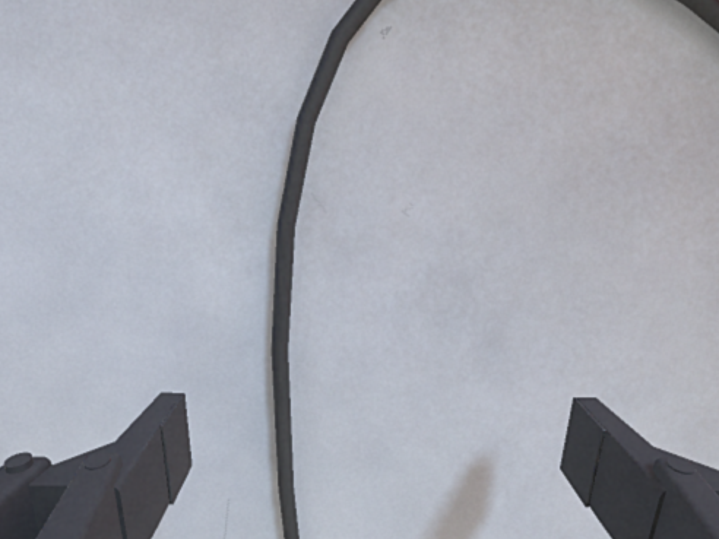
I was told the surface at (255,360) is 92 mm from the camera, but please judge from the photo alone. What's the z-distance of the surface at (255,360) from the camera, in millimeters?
About 139 mm.
